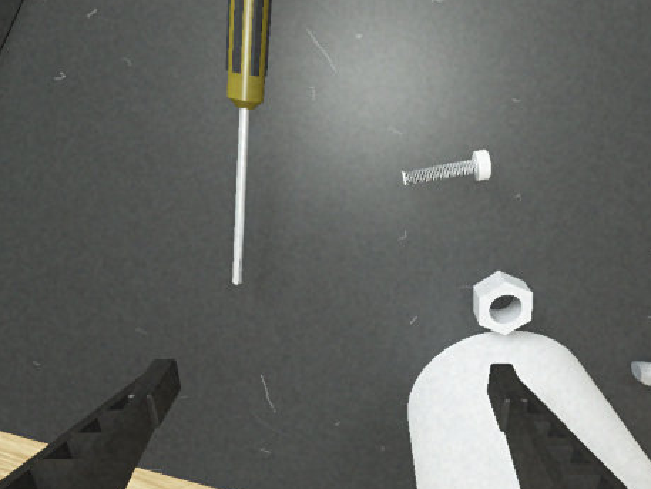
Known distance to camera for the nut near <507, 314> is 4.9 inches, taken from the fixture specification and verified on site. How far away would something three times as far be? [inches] 14.7 inches
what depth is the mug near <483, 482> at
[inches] 3.5 inches
